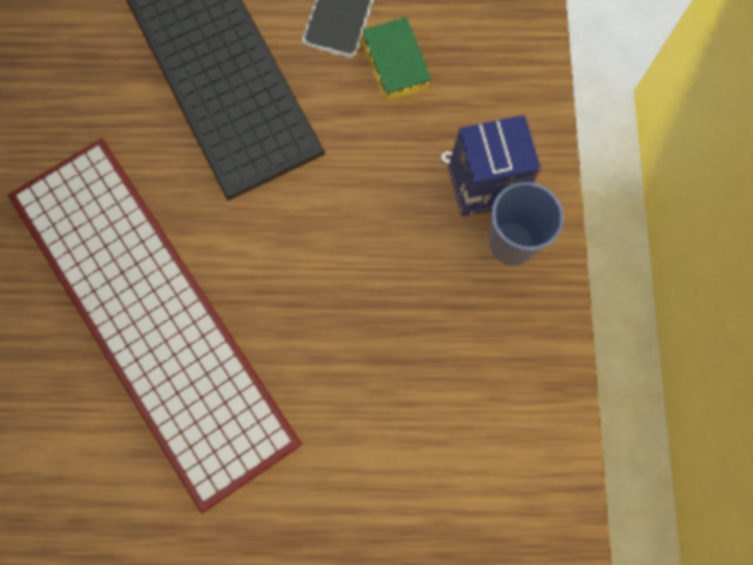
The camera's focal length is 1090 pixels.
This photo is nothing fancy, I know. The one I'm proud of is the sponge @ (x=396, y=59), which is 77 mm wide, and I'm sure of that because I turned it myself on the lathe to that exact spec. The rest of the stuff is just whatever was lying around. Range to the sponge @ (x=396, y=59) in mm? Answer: 1673 millimeters
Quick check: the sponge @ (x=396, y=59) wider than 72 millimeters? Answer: Yes
